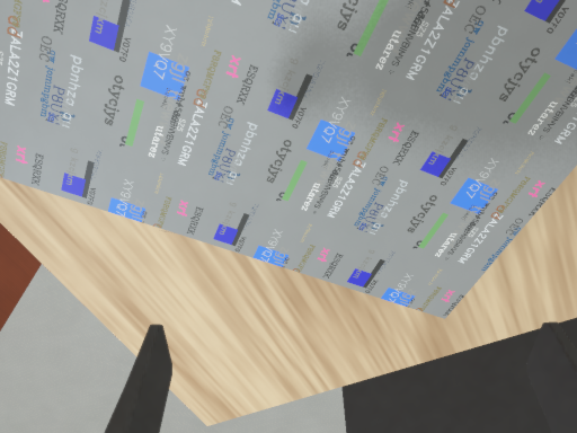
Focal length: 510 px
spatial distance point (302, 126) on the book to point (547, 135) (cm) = 9.3
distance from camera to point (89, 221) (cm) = 24.8
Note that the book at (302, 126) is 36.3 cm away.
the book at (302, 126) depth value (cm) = 36.3
